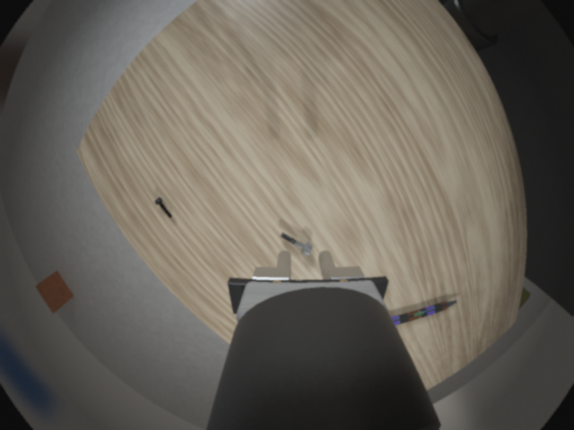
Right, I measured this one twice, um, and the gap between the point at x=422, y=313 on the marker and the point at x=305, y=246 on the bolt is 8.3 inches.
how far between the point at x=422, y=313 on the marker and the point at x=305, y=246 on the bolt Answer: 8.3 inches
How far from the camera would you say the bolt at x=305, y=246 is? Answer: around 8.2 inches
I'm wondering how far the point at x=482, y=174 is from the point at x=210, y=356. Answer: around 74.7 inches
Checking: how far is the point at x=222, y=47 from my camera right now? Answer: around 6.2 inches
